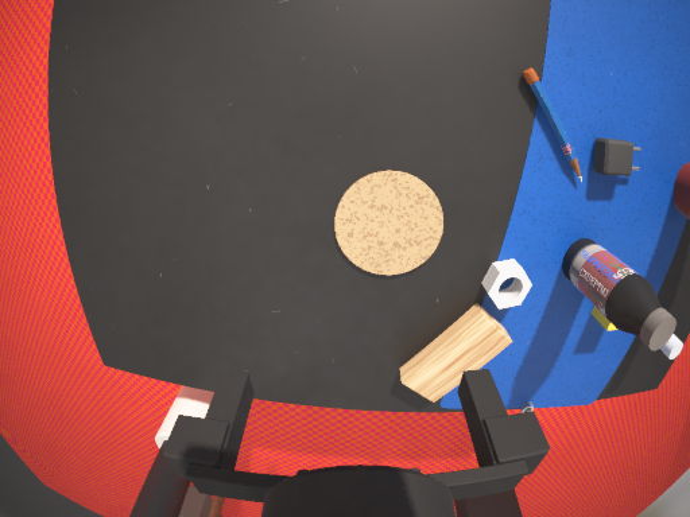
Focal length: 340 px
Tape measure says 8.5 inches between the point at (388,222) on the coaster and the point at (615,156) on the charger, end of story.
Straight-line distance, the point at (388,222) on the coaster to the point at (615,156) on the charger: 8.5 inches.
